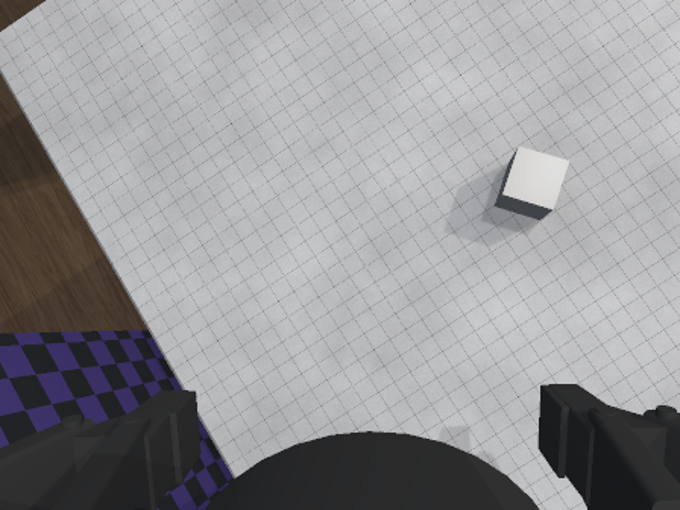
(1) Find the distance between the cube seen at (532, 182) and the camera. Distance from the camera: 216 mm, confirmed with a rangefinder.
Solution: 216 mm
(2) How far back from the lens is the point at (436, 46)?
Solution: about 254 mm
